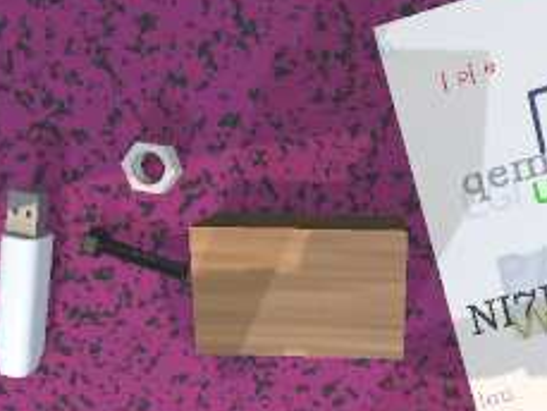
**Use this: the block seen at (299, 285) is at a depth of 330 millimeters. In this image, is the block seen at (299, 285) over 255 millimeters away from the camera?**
yes

